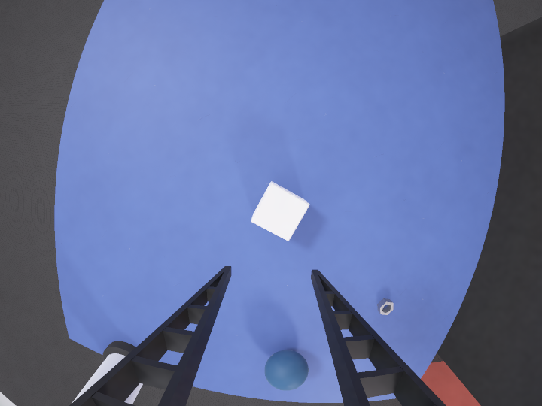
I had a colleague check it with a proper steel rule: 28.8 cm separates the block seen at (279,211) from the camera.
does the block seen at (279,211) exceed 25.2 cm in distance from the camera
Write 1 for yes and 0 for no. 1
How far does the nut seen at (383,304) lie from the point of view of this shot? The camera is 35.1 cm from the nut seen at (383,304).
